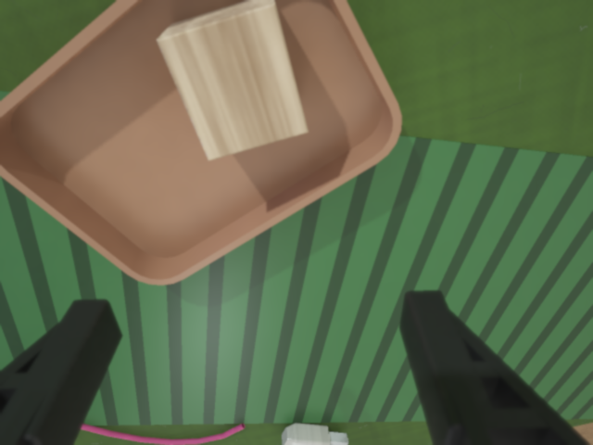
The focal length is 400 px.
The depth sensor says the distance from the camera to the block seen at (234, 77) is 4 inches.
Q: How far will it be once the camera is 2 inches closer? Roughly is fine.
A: 2 inches
